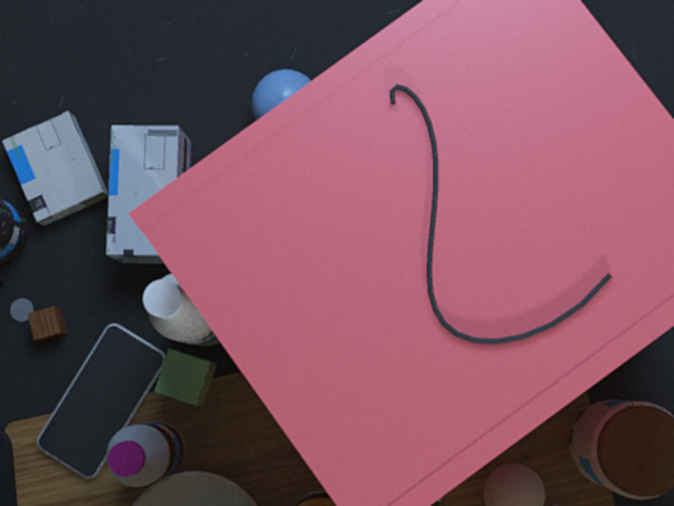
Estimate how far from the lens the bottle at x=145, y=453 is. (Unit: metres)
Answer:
Close to 1.04 m.
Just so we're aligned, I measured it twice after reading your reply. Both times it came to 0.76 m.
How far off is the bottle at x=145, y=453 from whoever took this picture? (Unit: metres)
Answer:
0.76 m, going by the figure you gave.
